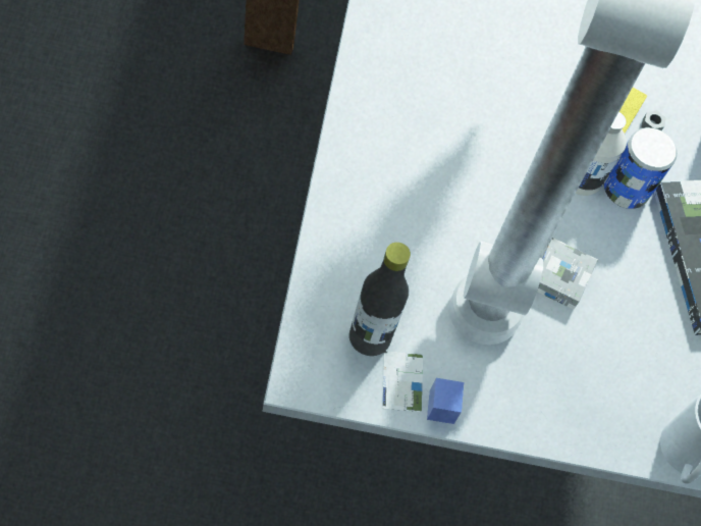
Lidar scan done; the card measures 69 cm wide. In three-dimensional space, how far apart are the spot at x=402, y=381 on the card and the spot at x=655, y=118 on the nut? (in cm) approx. 63 cm
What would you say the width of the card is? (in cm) Roughly 5 cm. The 69 cm figure must have the wrong number or unit.
